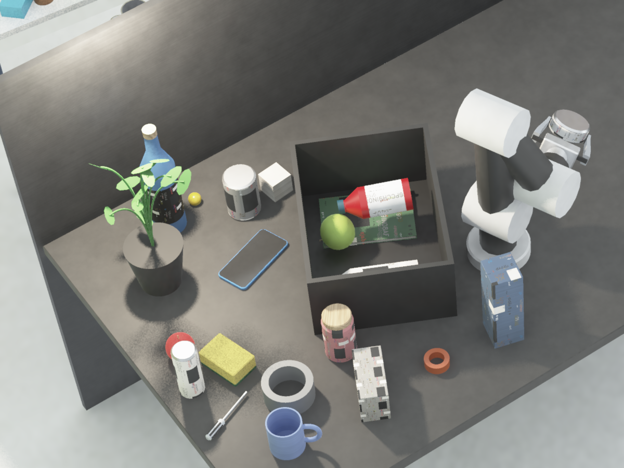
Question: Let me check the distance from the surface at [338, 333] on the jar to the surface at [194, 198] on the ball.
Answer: about 0.56 m

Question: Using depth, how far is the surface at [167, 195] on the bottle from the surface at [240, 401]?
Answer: about 0.5 m

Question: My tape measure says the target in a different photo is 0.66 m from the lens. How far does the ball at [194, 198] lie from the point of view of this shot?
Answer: about 4.39 m

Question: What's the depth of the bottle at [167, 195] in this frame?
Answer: about 4.26 m

